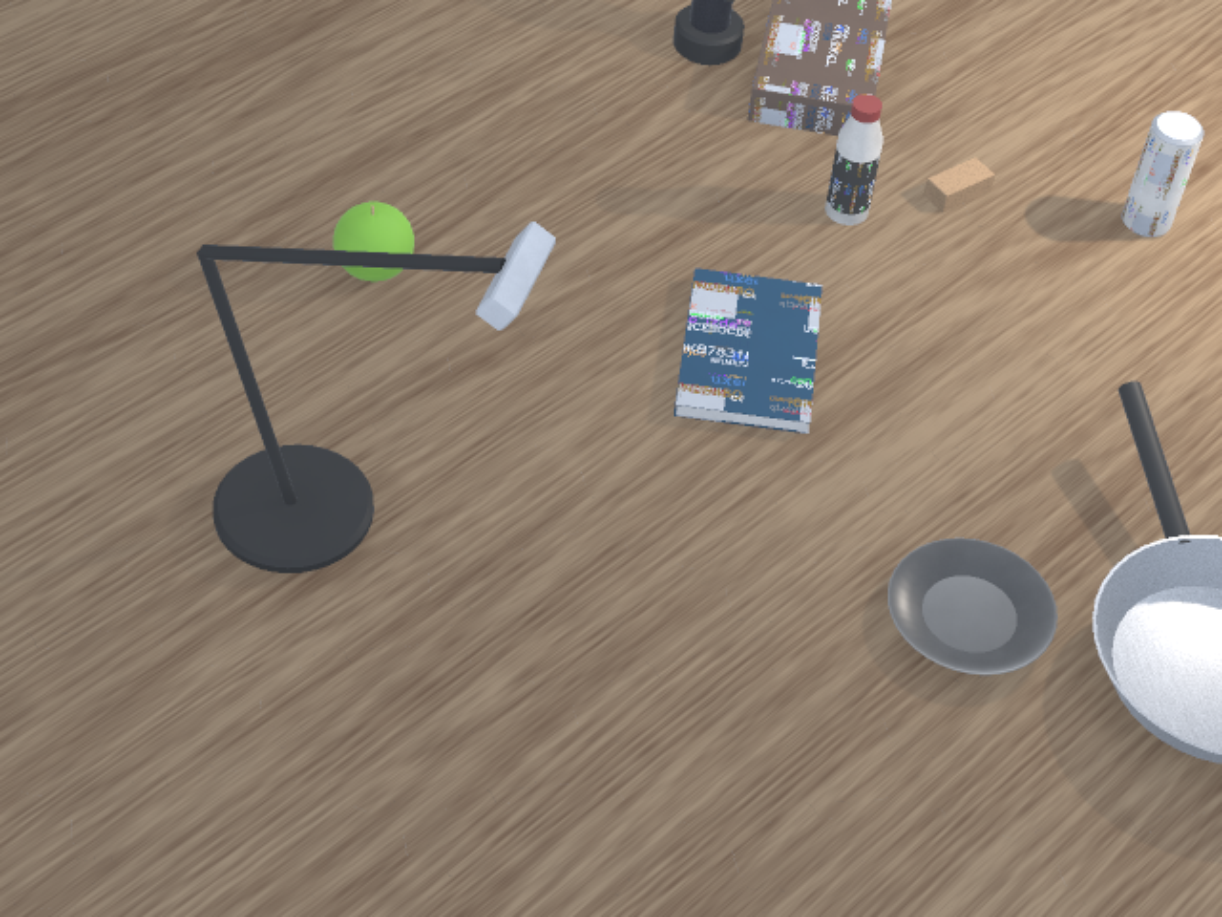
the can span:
14 cm
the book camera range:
204 cm
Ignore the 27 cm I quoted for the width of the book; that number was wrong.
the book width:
13 cm
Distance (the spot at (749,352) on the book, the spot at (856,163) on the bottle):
25 cm
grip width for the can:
5 cm
